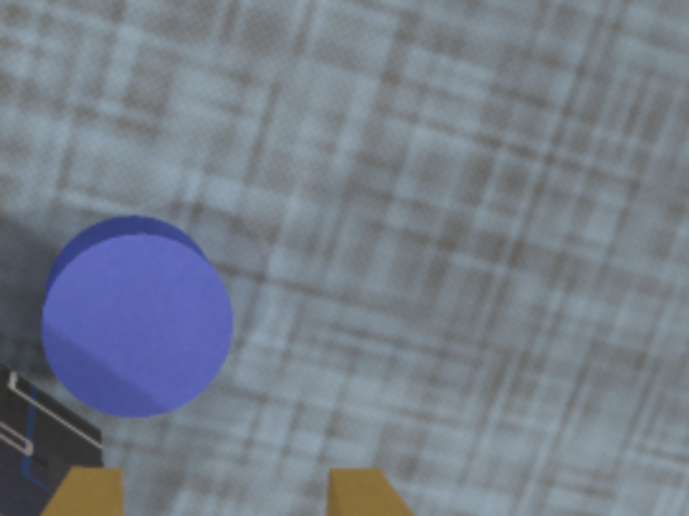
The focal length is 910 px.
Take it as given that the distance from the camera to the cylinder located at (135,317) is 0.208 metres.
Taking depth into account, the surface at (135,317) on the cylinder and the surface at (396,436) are 0.091 metres apart.
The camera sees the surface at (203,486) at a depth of 0.249 metres.
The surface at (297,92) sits 0.233 metres from the camera.
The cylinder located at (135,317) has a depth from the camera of 0.208 metres.
